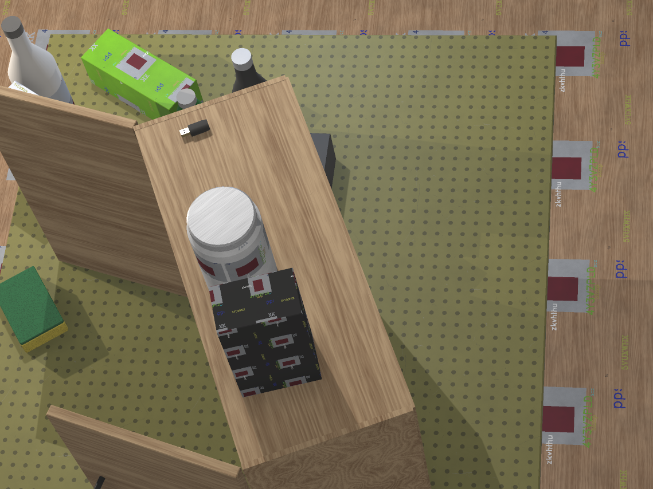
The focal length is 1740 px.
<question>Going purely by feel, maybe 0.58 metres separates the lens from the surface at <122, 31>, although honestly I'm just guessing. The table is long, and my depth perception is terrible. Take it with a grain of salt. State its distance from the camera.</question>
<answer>Looks like 3.85 metres.</answer>
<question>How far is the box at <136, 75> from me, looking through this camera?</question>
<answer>It's 2.8 metres away.</answer>
